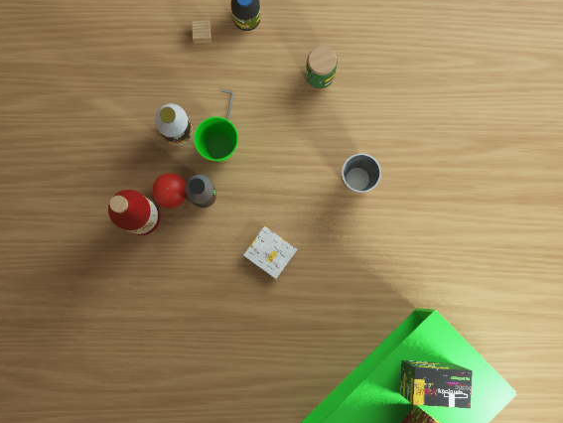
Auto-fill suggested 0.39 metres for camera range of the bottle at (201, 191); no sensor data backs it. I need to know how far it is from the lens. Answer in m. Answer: 1.91 metres
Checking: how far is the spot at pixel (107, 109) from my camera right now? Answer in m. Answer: 2.1 metres
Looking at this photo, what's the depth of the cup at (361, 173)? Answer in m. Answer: 2.08 metres
